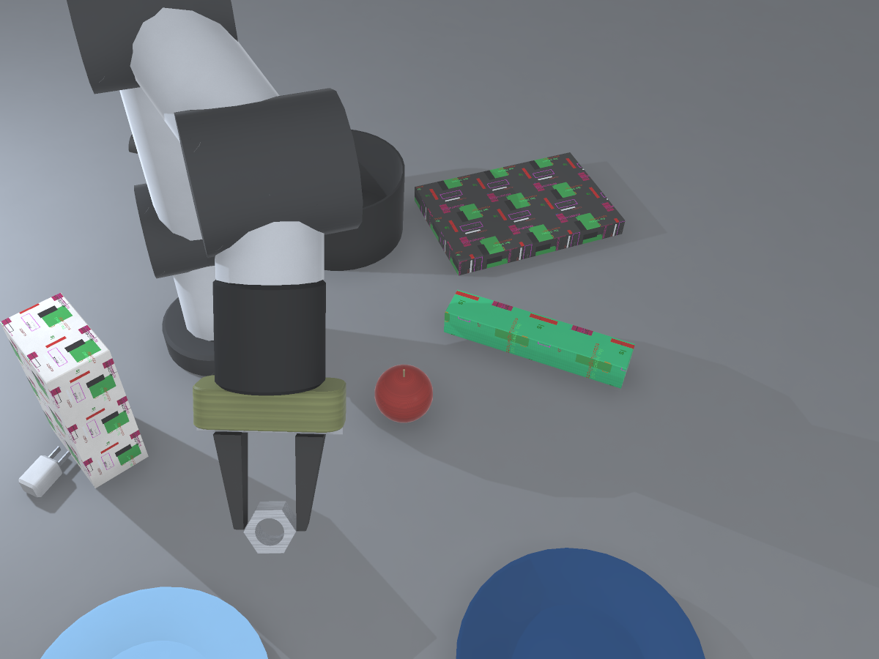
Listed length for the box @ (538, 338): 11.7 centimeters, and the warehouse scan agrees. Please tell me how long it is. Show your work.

True span = 11.7 cm (from the question)
Answer: 11.7 cm
